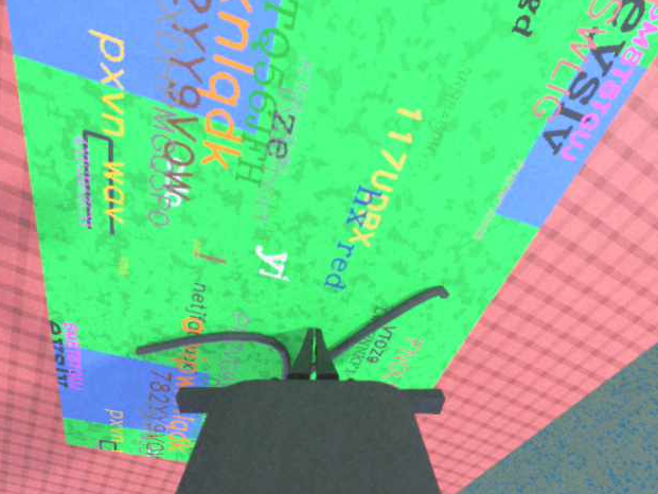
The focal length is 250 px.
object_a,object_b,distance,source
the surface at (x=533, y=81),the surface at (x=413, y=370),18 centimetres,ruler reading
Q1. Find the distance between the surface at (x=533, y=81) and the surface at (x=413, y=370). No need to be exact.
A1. 18 centimetres.

